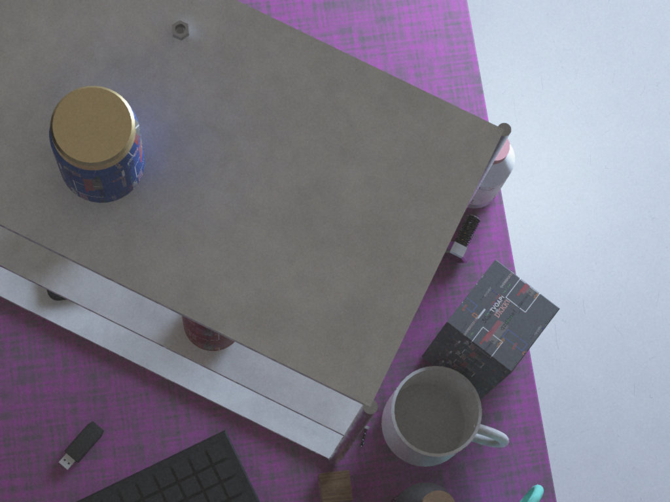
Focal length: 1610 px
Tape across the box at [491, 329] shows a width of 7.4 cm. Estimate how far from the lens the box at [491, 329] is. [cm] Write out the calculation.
True size = 7.4 cm (given)
Endpoints: (458, 307), (523, 356)
Apparent size = √((523 − 458)² + (356 − 307)²) = 81 px
Depth = focal length × true size ÷ apparent size = 1610 × 7.4 ÷ 81 = 147.1 cm
